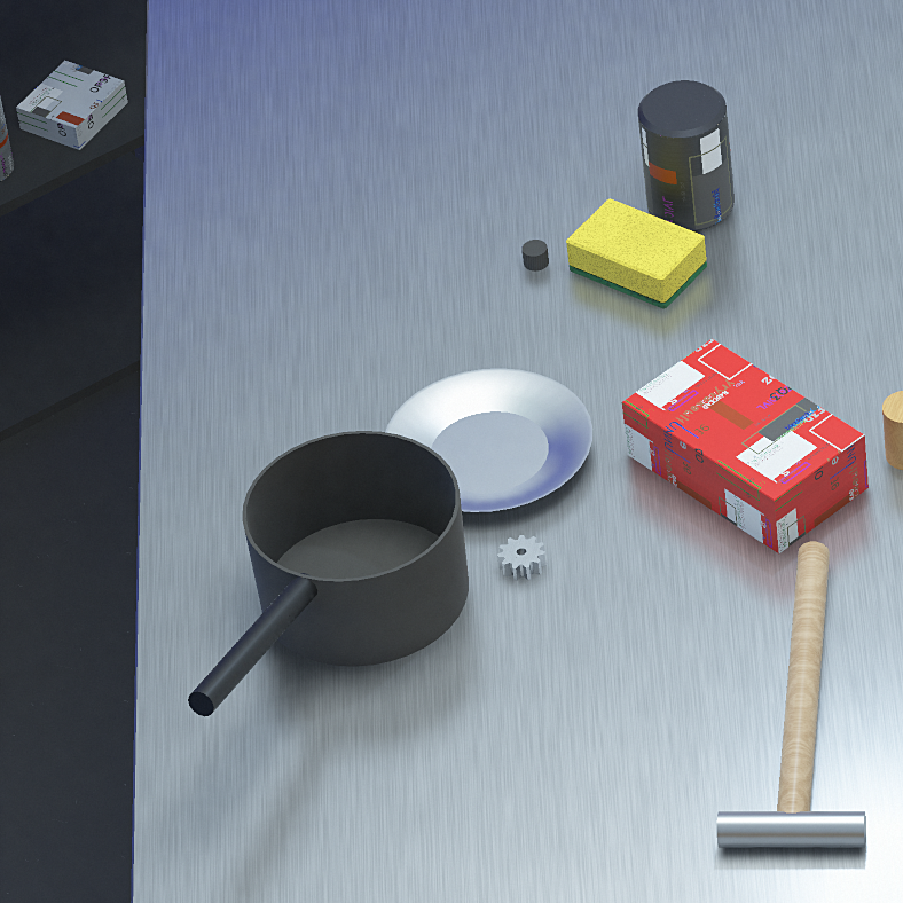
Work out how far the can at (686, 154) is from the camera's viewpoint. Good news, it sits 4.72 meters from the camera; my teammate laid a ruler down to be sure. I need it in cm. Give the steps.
Depth = 472.0 cm (given)
No estimate is needed, so the answer is 472.0 cm.
